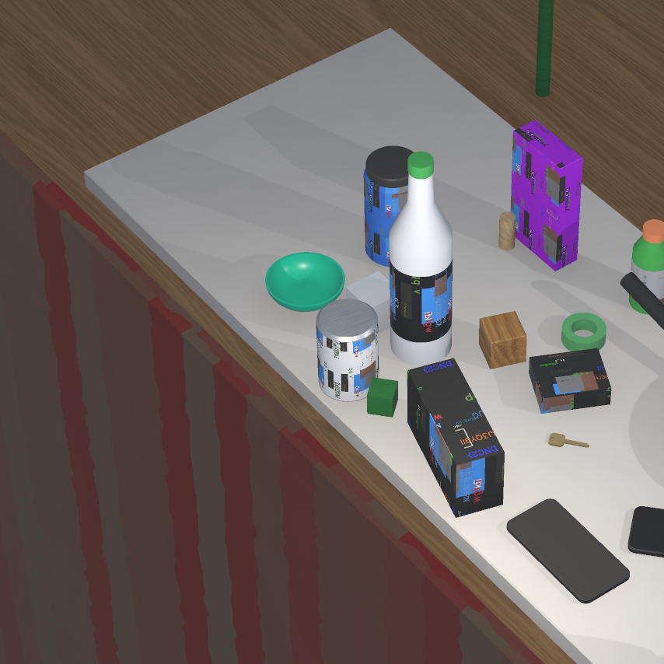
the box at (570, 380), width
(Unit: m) Approx. 0.09 m
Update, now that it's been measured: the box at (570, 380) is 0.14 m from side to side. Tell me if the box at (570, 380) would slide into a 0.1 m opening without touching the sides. Nope
